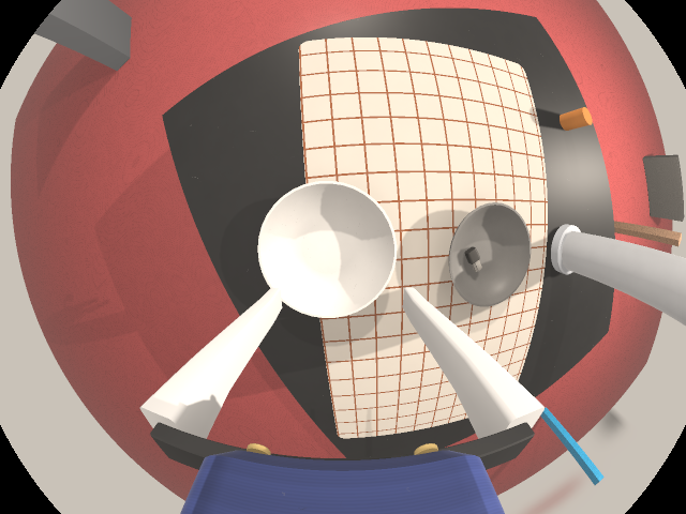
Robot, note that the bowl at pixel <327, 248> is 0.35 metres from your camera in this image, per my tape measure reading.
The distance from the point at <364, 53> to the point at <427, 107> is 0.141 metres.
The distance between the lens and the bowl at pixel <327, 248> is 0.35 metres.
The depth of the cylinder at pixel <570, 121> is 0.27 metres.
